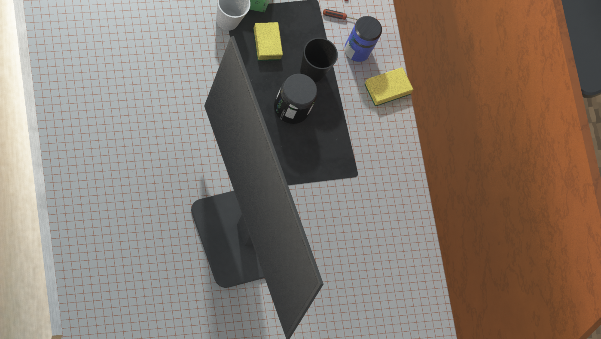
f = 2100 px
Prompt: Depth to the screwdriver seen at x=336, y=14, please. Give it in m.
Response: around 5.07 metres

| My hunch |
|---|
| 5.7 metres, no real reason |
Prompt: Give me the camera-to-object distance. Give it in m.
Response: around 5.07 metres

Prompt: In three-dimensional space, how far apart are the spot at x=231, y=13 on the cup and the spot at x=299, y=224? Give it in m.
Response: around 0.86 metres

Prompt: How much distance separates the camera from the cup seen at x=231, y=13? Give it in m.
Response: around 5.02 metres

